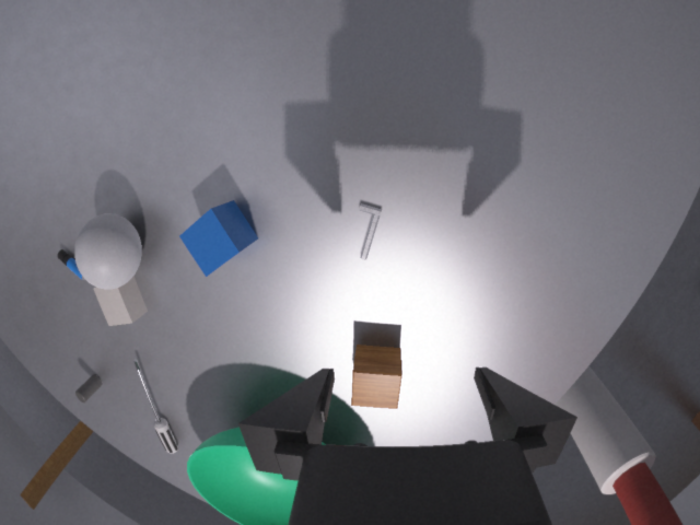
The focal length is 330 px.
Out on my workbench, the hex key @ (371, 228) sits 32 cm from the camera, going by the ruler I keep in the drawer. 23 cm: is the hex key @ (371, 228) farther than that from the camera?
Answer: Yes.
